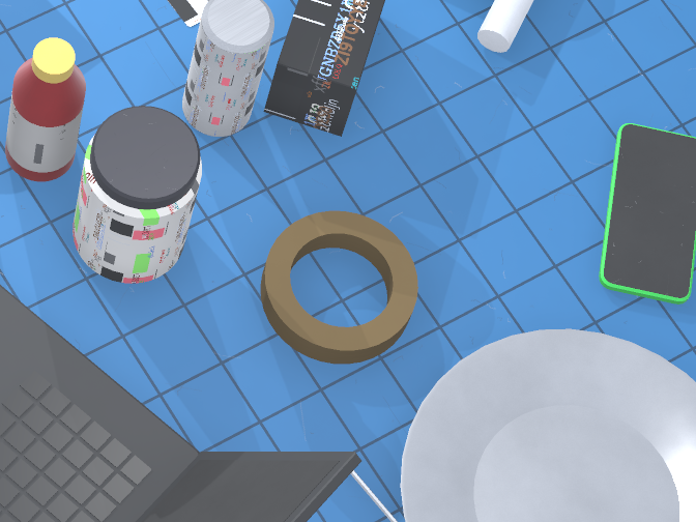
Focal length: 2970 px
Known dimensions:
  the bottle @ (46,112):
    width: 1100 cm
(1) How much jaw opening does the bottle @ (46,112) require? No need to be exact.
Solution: It looks closer to 5 cm, so I'd double-check that 1100 cm.
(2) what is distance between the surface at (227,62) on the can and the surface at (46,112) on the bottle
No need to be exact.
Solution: Just about 14 cm.
